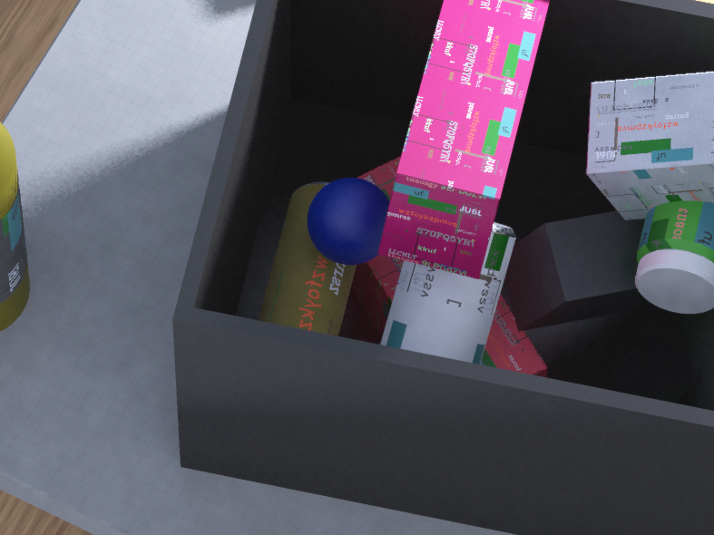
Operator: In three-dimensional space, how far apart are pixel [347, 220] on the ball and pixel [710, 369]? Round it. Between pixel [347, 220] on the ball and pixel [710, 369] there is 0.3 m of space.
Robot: 0.3 m
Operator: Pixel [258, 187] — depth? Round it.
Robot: about 3.3 m
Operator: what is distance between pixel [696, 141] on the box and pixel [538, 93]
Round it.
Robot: about 0.2 m
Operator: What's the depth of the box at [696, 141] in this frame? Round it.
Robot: about 3.1 m
